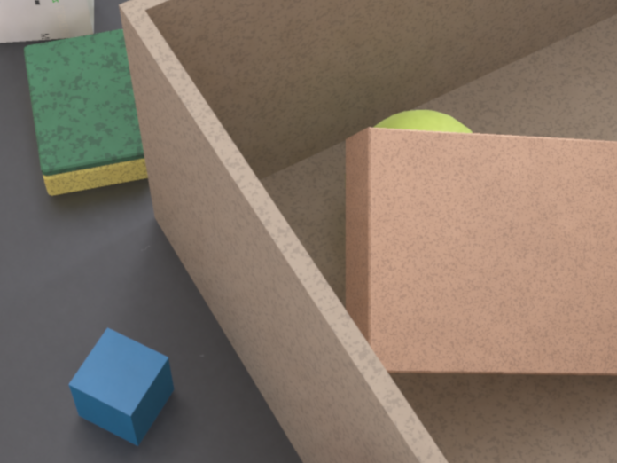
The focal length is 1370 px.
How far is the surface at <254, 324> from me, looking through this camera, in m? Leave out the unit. 0.624
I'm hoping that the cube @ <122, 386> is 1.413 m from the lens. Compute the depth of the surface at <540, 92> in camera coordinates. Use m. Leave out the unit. 0.778
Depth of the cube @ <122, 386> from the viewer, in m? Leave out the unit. 0.644
